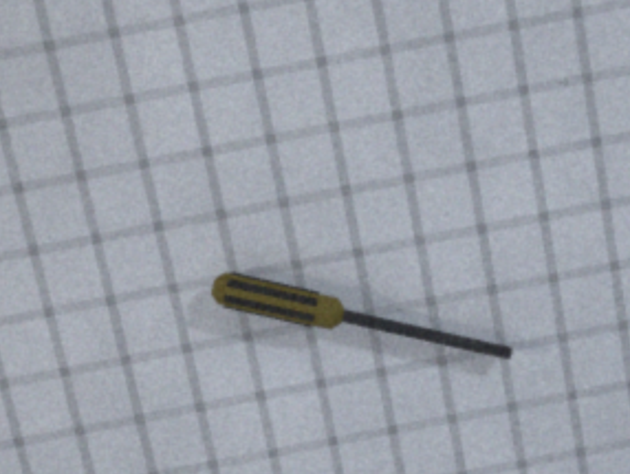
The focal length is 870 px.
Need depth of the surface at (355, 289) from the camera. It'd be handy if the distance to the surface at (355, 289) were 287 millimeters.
317 millimeters from the camera.
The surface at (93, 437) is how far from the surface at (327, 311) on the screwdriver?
Roughly 101 millimeters.
